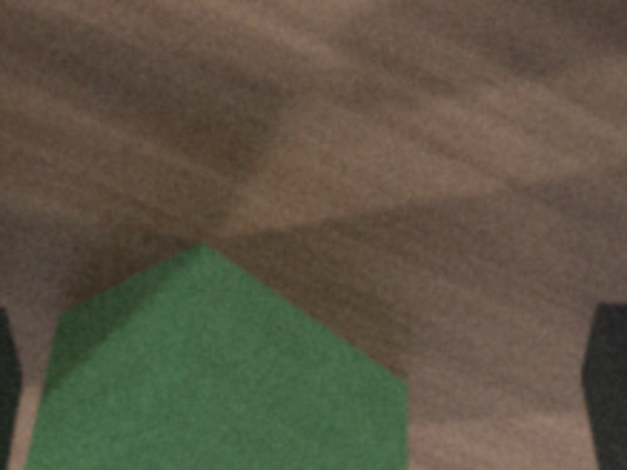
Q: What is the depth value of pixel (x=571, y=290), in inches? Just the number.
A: 6.9
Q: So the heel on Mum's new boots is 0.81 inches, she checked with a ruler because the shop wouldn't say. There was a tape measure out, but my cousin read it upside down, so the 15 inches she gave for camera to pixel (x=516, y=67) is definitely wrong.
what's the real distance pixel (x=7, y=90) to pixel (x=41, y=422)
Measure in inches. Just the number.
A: 2.1
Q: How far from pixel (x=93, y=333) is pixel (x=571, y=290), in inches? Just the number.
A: 2.8
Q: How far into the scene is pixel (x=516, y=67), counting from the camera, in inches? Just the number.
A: 5.5
